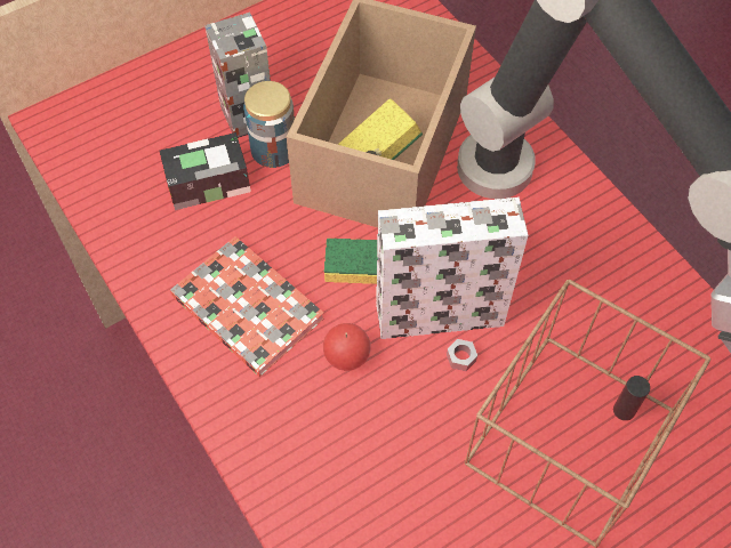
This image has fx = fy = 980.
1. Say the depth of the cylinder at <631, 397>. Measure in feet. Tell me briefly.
4.3 ft or so.
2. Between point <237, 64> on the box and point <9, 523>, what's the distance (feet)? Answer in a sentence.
I get 3.9 ft.
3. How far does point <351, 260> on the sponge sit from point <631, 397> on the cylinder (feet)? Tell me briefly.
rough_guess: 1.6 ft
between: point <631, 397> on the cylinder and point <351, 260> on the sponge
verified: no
Roughly 1.5 ft.
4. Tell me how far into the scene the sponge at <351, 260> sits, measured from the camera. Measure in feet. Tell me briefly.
Close to 4.8 ft.
